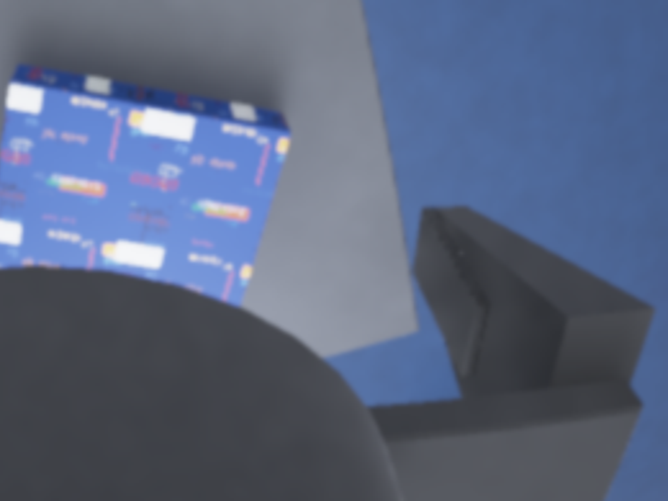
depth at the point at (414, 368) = 1675 millimetres
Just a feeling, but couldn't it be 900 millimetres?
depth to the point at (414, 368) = 1675 millimetres
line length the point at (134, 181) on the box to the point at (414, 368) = 1234 millimetres
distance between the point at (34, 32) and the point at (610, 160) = 1259 millimetres
